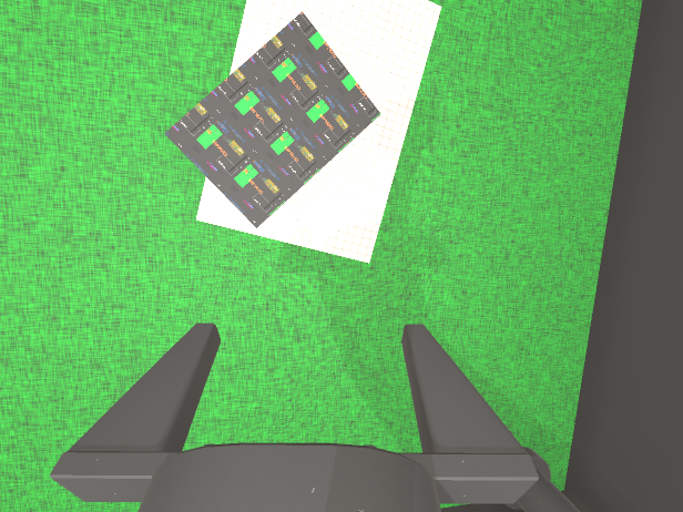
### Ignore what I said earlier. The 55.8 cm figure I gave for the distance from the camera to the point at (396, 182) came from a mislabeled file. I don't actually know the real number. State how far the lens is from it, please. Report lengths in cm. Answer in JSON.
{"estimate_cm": 40.1}

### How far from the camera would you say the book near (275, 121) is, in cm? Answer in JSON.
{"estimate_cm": 34.7}

